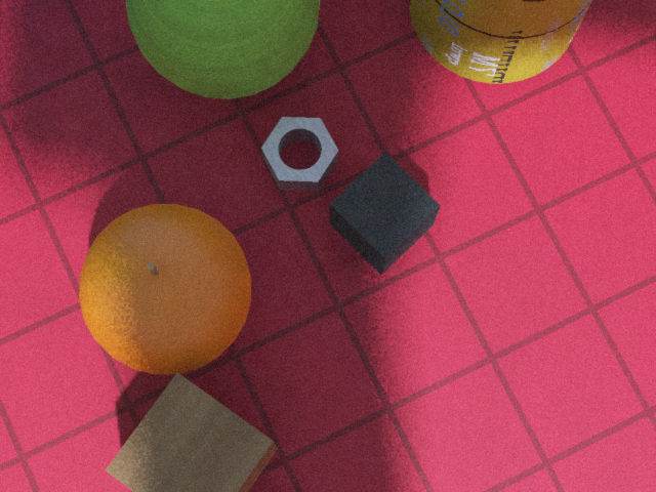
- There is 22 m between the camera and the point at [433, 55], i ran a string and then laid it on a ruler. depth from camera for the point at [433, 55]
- It looks closer to 0.467 m, so I'd double-check that 22 m.
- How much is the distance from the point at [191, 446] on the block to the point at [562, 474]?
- around 0.14 m
